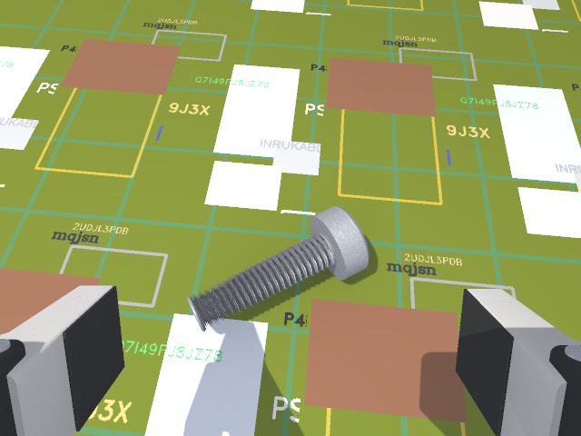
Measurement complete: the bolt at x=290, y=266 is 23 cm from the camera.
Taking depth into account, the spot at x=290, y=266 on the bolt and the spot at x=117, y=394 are 11.5 cm apart.
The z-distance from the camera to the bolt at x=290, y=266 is 23 cm.
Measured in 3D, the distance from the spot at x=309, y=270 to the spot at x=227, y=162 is 11.1 cm.
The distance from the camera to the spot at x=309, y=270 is 23.5 cm.
